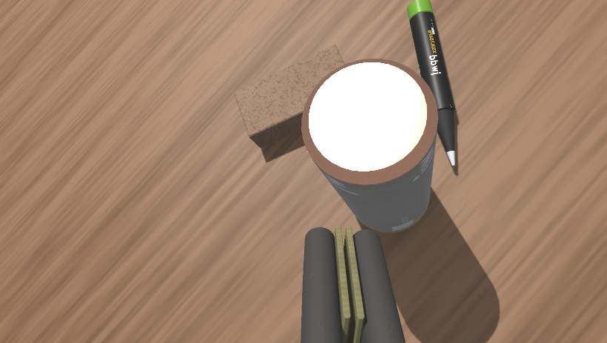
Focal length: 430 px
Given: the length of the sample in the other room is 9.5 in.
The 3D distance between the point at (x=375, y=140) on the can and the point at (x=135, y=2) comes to 13.1 in.
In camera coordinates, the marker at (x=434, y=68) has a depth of 11.2 in.
